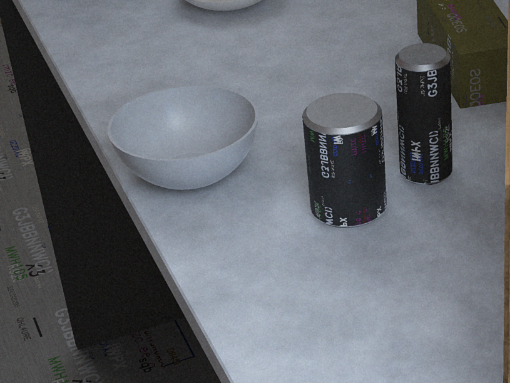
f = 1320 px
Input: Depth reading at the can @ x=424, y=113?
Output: 126 centimetres
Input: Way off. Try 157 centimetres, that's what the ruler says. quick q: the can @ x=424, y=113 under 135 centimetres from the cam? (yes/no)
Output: No
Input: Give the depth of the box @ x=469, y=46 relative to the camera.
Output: 175 centimetres
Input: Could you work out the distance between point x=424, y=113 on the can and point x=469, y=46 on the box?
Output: 22 centimetres
